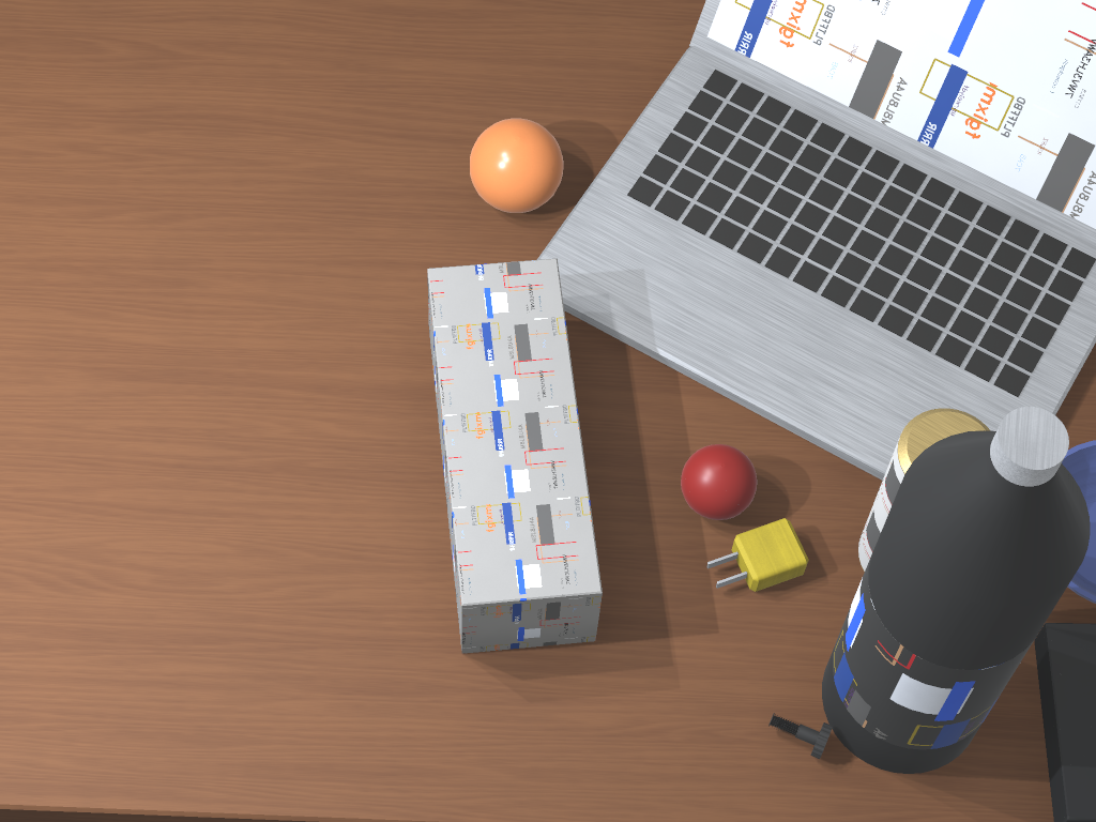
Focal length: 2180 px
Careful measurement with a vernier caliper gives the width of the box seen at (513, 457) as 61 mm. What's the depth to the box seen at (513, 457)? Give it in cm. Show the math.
Actual size = 6.1 cm, as given
Edge pixels: (442, 461), (583, 447)
Size in the image = √((583 - 442)² + (461 - 447)²) = 142 px
Depth = focal length · actual size / size in the image = 2180 · 6.1 / 142 = 93.6 cm
